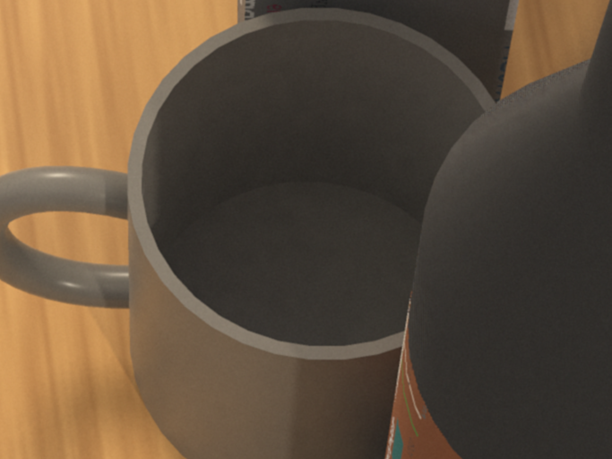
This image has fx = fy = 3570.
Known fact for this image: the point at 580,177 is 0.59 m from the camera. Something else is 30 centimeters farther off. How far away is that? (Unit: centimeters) 89 centimeters.
